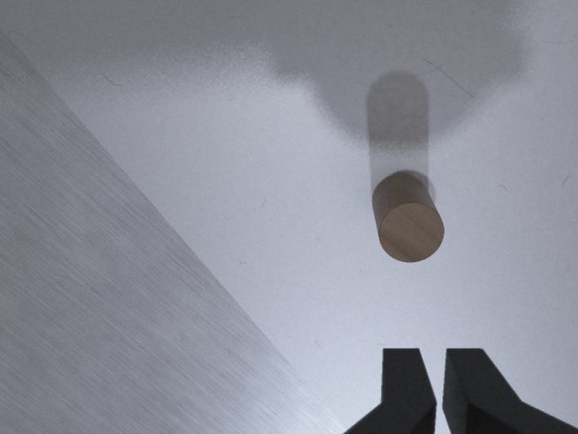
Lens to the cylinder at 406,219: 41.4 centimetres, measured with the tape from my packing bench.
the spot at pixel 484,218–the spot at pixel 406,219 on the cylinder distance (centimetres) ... 10.3
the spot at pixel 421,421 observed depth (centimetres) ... 12.8
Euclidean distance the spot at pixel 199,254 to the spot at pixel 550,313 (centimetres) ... 30
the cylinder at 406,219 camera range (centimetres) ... 41.4
